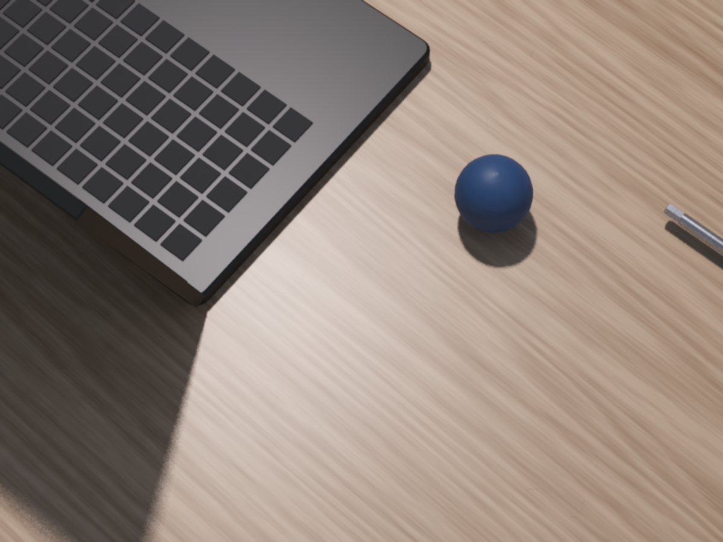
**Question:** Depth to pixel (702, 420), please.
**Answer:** 93.5cm

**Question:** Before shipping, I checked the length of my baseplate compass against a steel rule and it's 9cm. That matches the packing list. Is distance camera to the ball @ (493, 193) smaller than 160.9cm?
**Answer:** Yes

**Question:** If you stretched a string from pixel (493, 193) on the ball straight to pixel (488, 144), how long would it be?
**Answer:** 6.8cm

